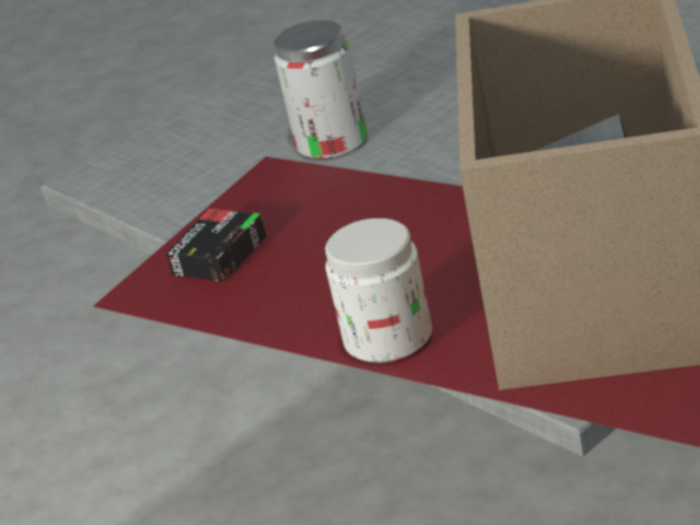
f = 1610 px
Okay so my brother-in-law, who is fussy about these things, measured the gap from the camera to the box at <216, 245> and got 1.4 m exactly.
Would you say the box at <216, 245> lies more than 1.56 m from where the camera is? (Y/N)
N
